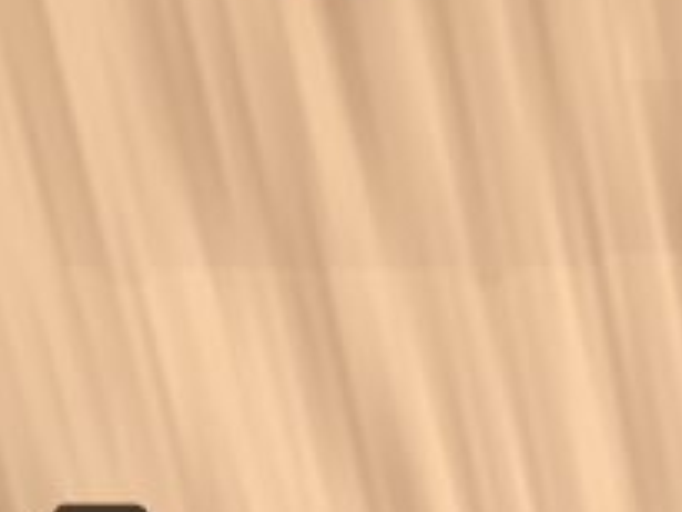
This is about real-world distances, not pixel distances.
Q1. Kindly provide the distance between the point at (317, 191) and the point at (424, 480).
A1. About 32 millimetres

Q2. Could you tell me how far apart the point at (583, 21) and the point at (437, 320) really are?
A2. About 33 millimetres

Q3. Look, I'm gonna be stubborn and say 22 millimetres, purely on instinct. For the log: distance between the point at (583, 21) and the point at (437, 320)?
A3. About 33 millimetres

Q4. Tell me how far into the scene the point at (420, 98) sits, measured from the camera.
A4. About 129 millimetres

